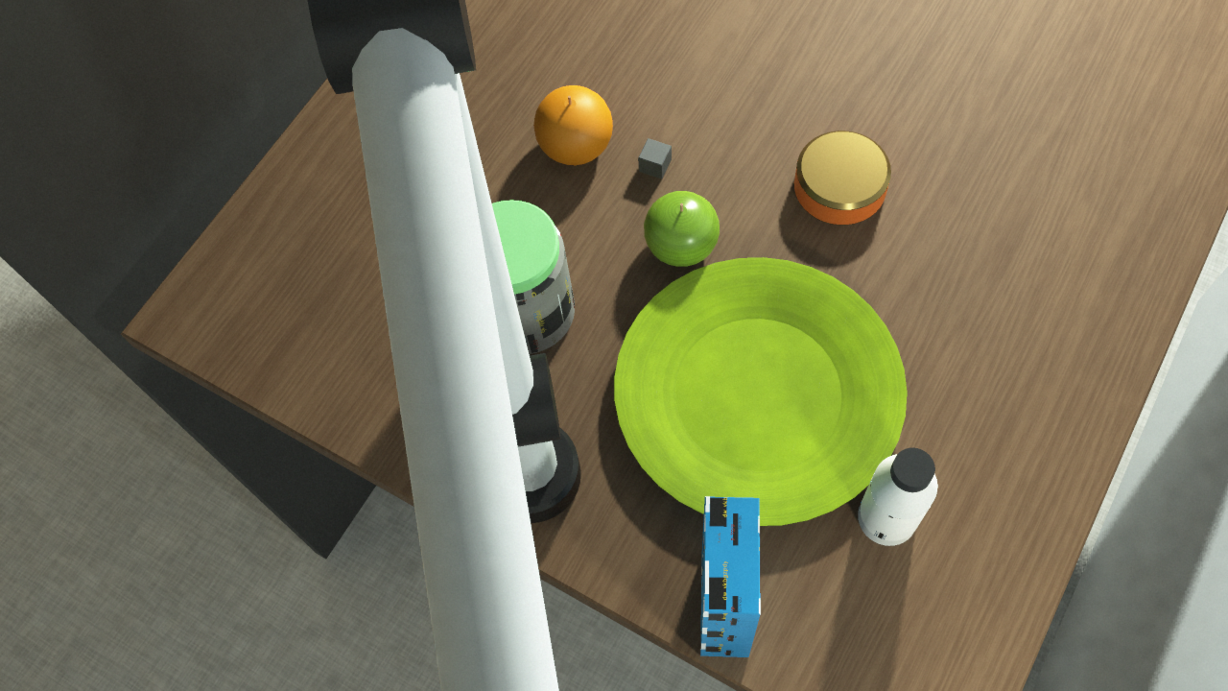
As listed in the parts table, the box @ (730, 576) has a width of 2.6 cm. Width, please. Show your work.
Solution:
True size ≈ 2.6 cm (as stated)
There's nothing to calculate: the width is 2.6 cm.
